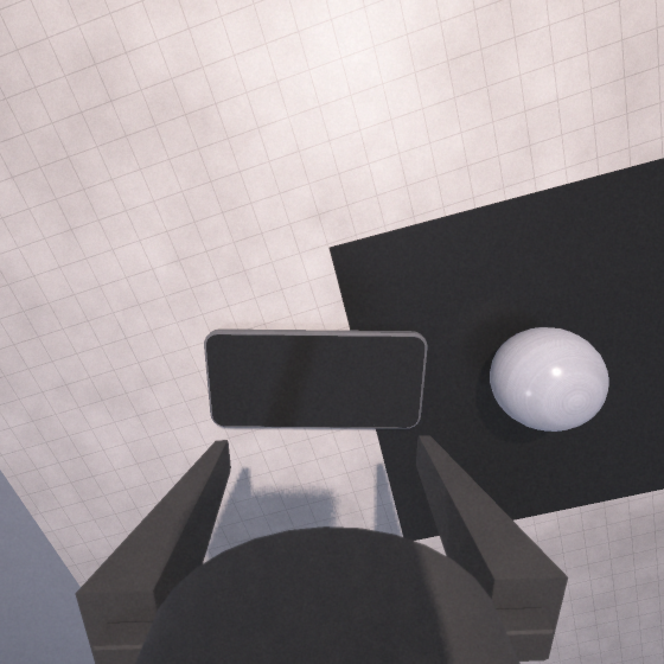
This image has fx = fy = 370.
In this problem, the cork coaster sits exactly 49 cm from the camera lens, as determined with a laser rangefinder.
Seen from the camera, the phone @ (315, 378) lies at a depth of 27 cm.
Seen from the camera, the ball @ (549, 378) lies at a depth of 21 cm.
